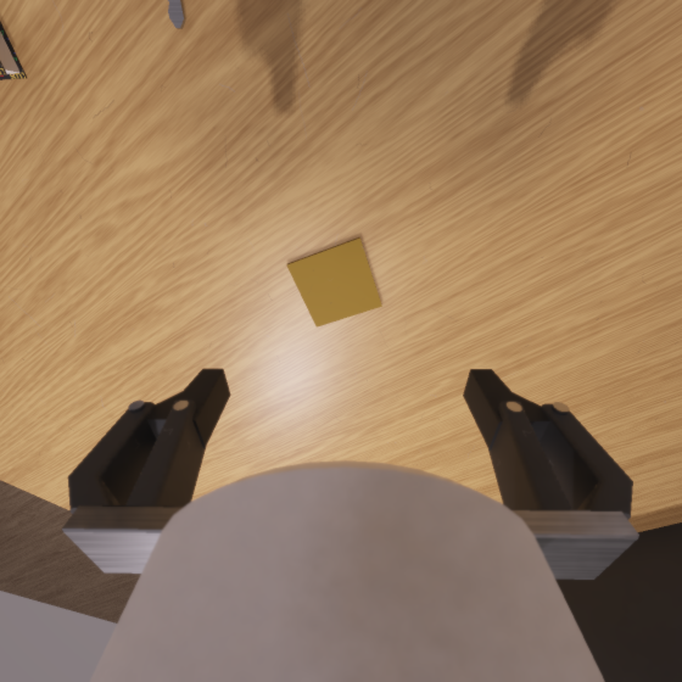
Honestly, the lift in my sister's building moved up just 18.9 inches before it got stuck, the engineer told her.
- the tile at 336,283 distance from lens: 8.2 inches
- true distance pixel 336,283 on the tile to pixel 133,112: 5.6 inches
